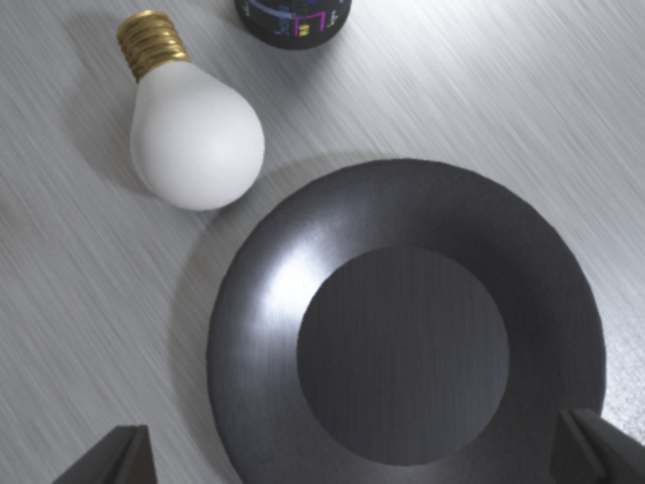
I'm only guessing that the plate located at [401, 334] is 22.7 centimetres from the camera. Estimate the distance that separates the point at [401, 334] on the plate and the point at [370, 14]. 16.2 centimetres
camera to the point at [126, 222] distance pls 26.6 centimetres
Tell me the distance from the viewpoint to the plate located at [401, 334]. 26.3 centimetres
